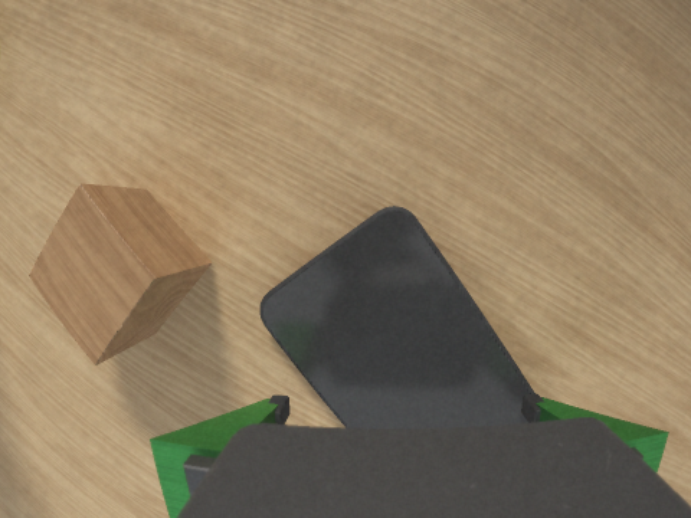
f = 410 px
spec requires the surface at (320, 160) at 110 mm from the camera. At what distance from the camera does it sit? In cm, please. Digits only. 15.1
